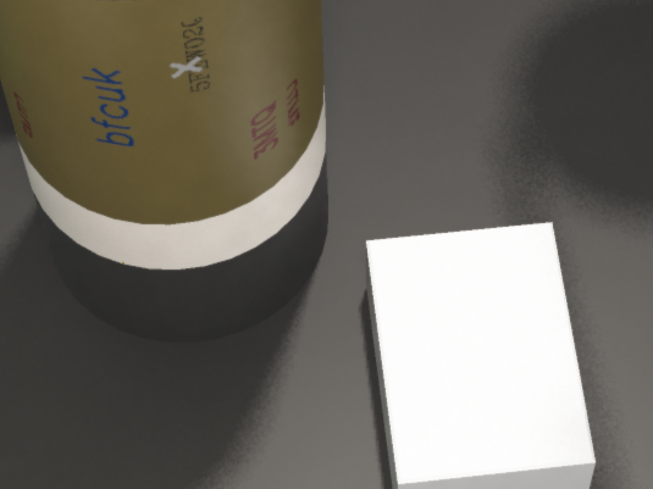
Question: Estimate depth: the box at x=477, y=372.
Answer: The camera is 19.6 inches from the box at x=477, y=372.

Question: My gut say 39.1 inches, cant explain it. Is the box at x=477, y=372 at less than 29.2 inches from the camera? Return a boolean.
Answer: true

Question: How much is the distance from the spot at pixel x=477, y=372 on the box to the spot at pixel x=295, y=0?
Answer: roughly 4.5 inches

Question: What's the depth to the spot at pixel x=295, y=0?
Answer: Roughly 17.1 inches from the viewpoint.

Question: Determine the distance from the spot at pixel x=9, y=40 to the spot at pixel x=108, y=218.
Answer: About 2.4 inches, straight-line.

